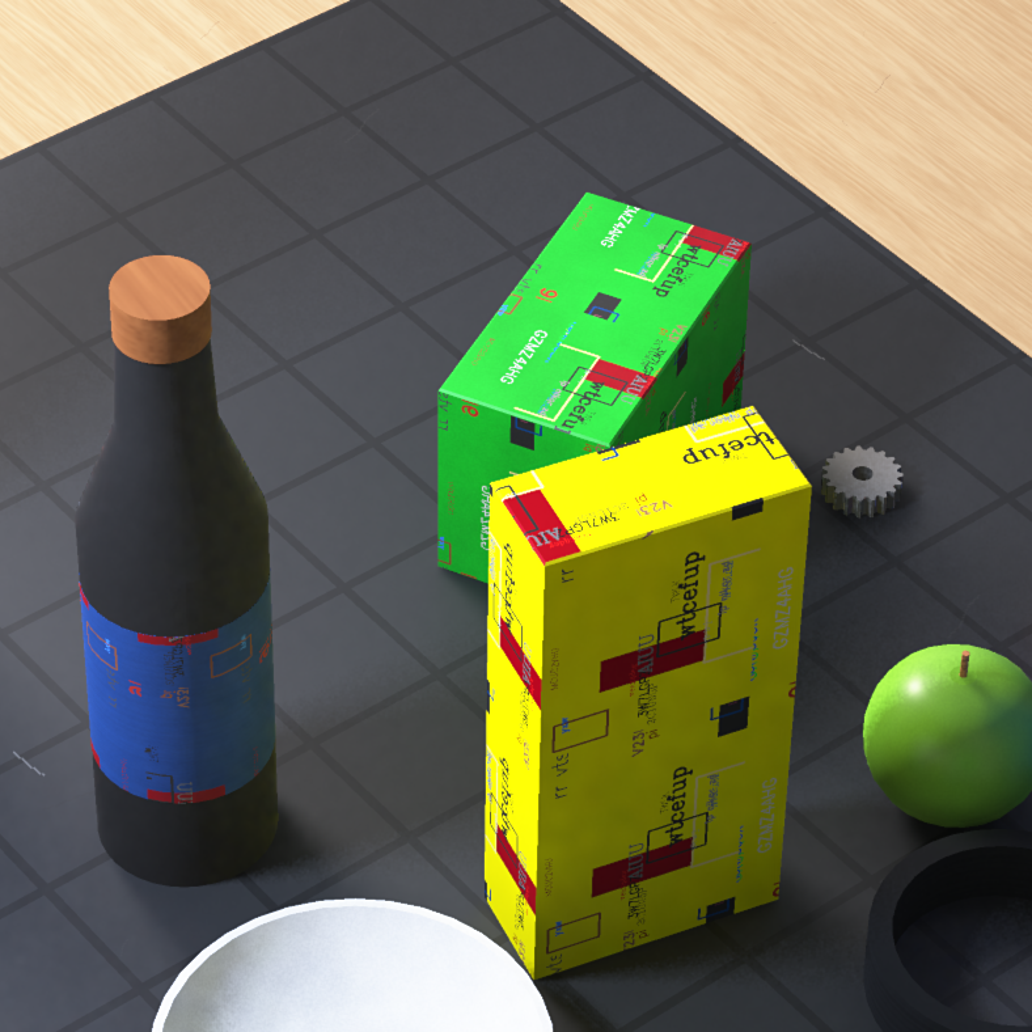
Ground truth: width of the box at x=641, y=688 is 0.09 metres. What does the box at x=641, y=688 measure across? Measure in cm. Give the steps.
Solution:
Physical span = 9.0 cm (your figure)
So the width is 9.0 cm.
